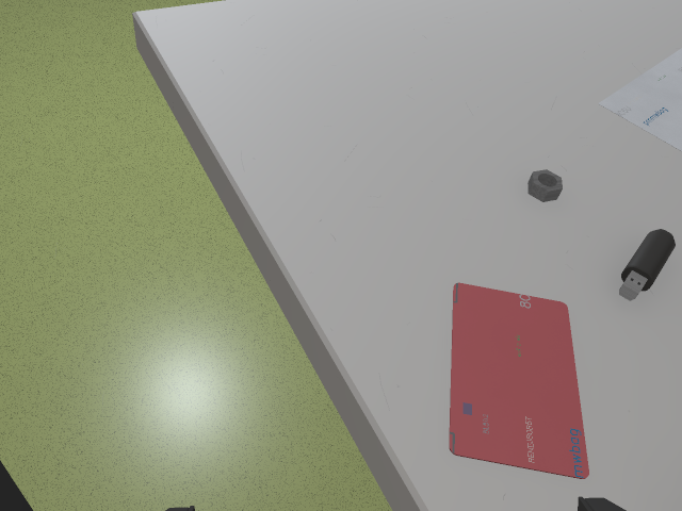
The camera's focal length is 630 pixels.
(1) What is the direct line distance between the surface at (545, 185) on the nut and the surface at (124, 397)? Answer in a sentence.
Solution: The 3D distance between the surface at (545, 185) on the nut and the surface at (124, 397) comes to 92cm.
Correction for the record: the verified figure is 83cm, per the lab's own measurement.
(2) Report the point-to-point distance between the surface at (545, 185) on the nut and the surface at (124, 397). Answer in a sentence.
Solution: Between the surface at (545, 185) on the nut and the surface at (124, 397), the distance is 83cm.
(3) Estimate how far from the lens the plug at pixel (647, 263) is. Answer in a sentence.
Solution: The depth of the plug at pixel (647, 263) is 27cm.
